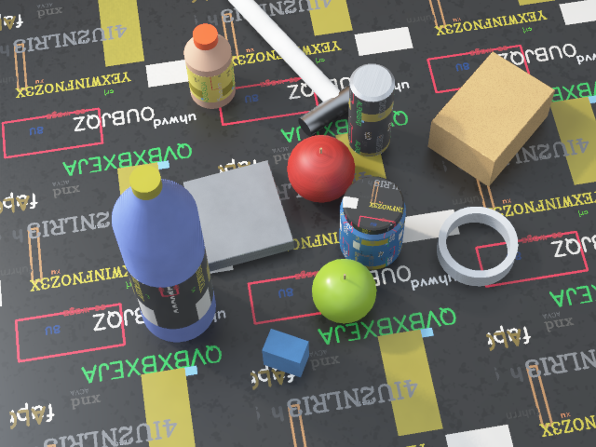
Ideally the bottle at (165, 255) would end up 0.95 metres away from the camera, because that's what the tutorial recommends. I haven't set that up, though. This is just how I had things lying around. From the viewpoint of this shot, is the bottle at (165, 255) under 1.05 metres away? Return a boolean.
False

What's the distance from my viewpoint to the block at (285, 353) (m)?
1.41 metres.

